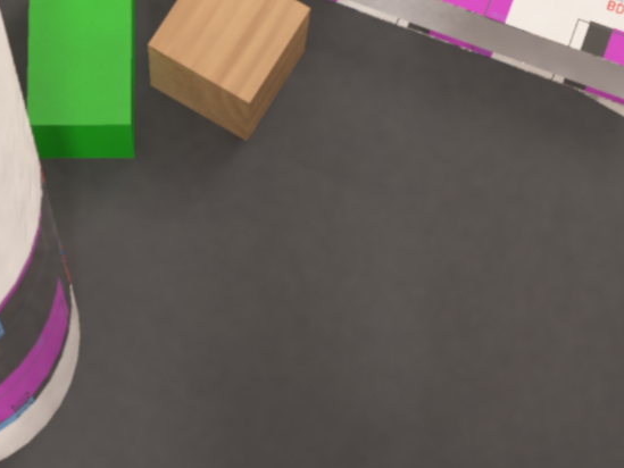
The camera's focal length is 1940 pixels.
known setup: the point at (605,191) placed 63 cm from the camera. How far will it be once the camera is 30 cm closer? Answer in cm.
33
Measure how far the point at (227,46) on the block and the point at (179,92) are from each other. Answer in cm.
3
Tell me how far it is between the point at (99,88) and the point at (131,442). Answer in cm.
11
